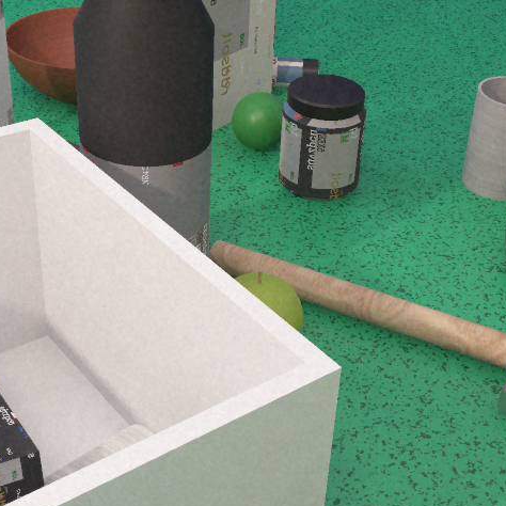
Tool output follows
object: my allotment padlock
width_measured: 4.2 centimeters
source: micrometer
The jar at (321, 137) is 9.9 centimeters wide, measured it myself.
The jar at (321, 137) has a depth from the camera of 117.9 centimeters.
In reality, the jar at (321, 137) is 9.9 centimeters wide.
